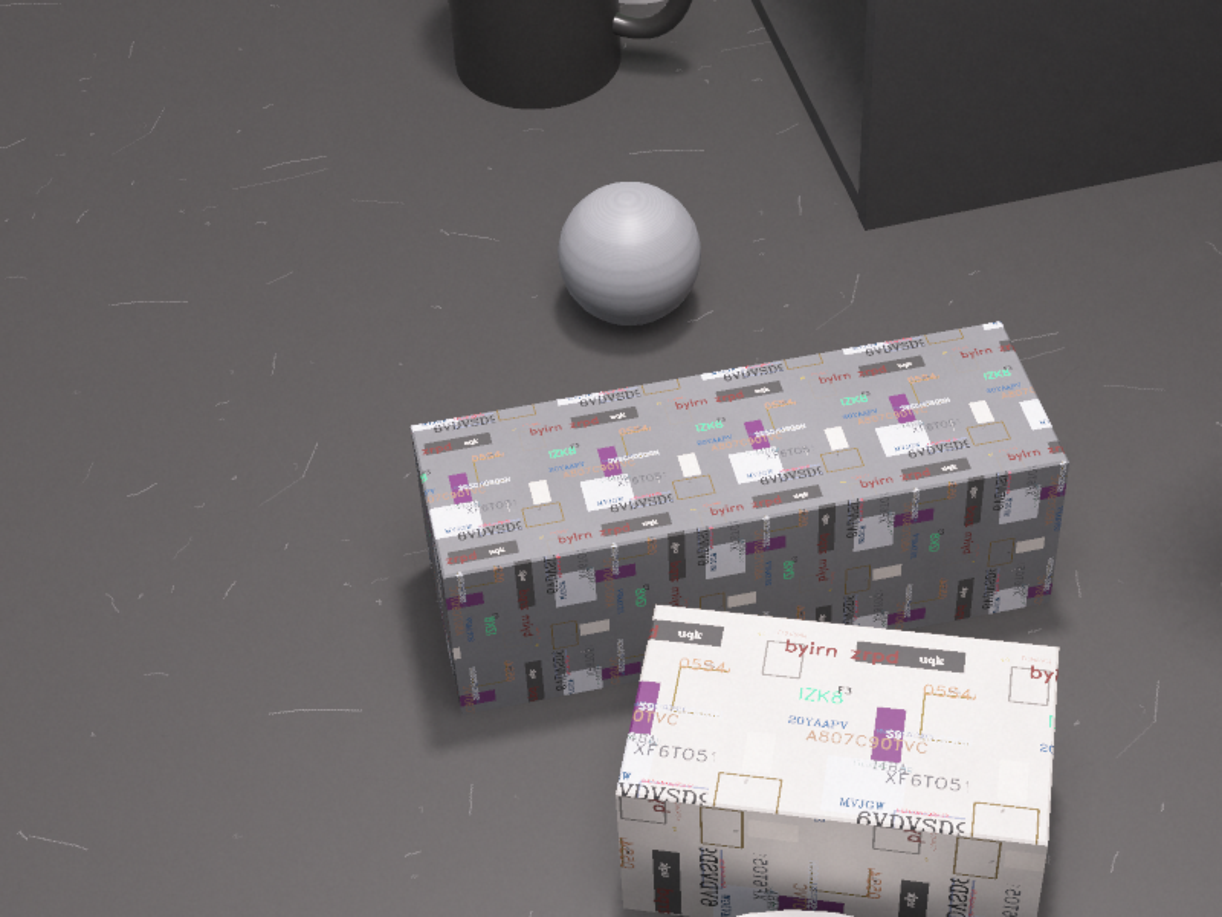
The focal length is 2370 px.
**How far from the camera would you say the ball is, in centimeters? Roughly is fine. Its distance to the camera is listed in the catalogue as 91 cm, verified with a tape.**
91

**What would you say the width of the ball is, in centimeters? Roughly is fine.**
6

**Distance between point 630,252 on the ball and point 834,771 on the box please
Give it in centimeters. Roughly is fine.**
27

